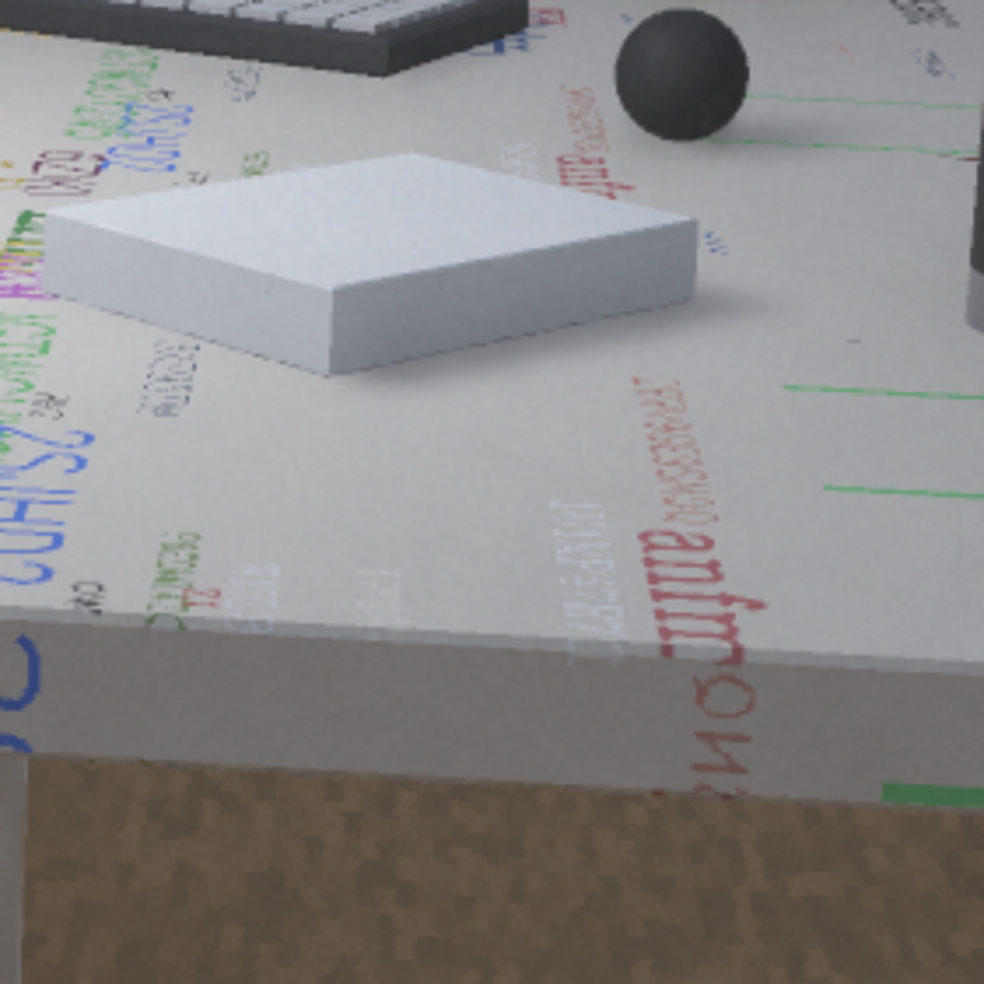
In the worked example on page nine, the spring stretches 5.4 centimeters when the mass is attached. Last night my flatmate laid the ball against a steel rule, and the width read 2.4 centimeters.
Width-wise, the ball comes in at 2.4 centimeters.
